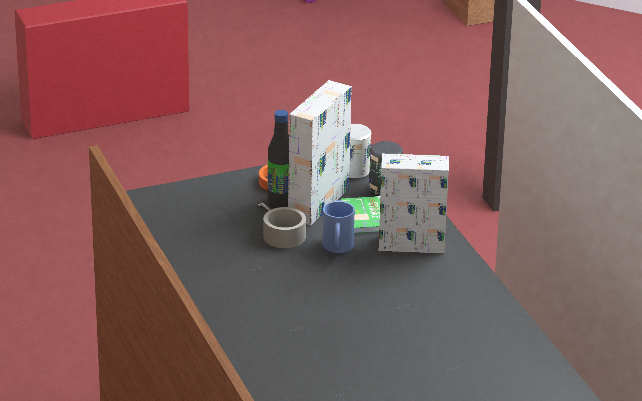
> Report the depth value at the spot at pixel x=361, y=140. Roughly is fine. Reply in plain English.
Roughly 5.1 m from the viewpoint.
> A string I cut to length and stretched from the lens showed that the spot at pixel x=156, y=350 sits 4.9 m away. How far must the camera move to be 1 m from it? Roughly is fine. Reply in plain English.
That comes to 3.9 m.
